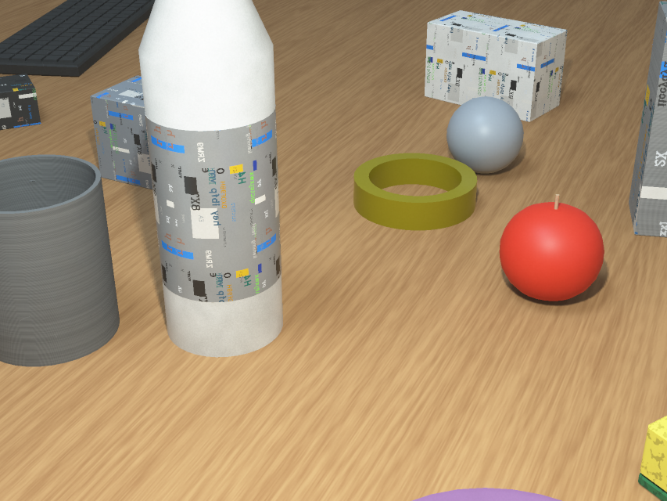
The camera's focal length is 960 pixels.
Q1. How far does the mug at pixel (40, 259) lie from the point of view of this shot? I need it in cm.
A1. 56.1 cm

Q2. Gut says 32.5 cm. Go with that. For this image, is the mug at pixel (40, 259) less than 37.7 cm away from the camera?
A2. No

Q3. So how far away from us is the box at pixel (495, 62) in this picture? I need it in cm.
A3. 96.2 cm

